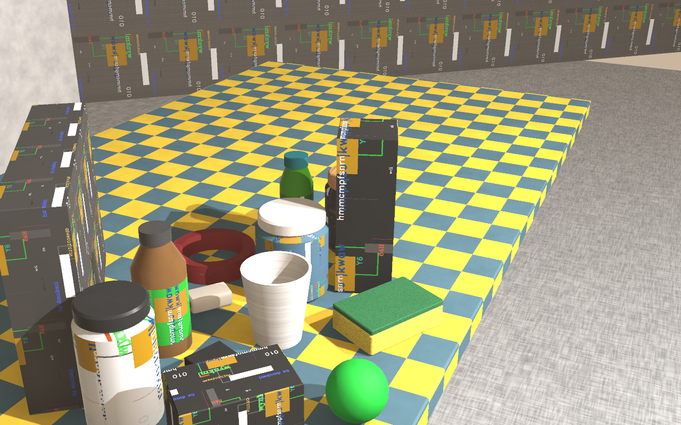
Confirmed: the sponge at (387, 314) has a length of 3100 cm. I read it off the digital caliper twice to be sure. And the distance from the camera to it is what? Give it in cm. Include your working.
3100 cm can't be right, so I'll go by the picture.
Actual size ≈ 10.7 cm
Edges: (341, 333), (436, 296)
Size in pixels = √((436 - 341)² + (333 - 296)²) = 102 px
Focal length ≈ 750 px
Depth = focal length · actual size / size in pixels = 750 · 10.7 / 102 = 78.7 cm
